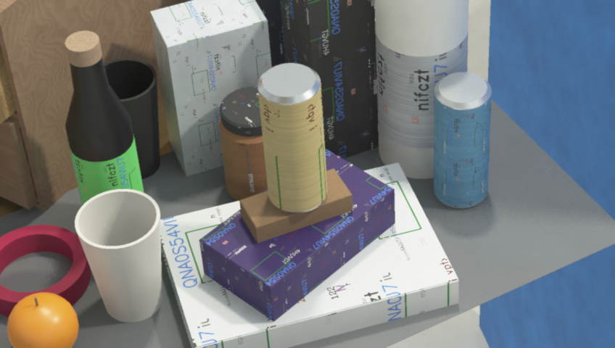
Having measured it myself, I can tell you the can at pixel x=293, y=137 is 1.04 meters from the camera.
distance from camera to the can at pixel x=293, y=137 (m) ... 1.04
